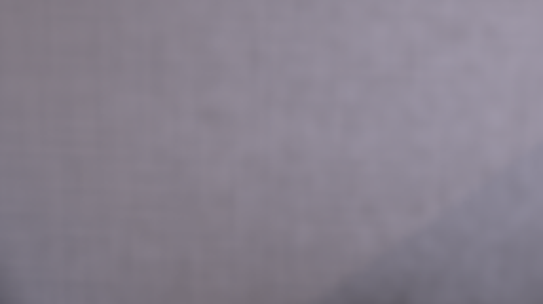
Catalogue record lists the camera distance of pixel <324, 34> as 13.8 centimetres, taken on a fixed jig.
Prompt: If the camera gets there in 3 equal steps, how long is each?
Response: 4.6 centimetres

